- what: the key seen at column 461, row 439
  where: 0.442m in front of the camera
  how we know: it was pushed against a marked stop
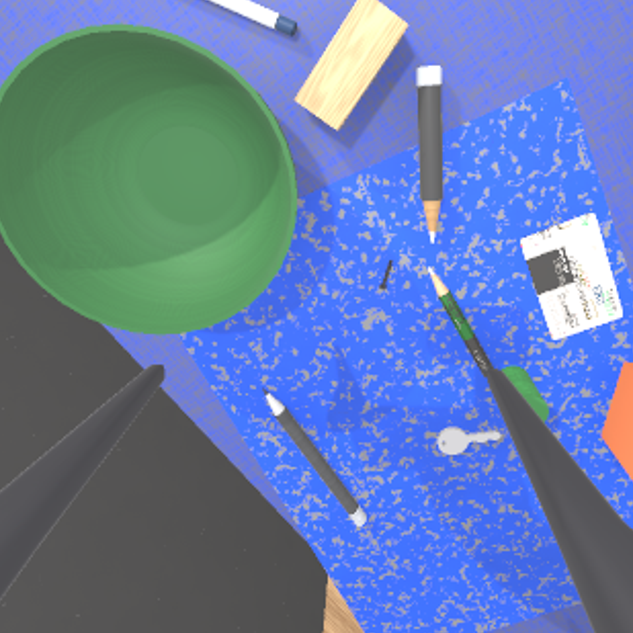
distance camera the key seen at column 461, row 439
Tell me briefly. No need to estimate: it's 0.442m.
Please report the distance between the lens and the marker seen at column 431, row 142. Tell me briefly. Depth: 0.297m.
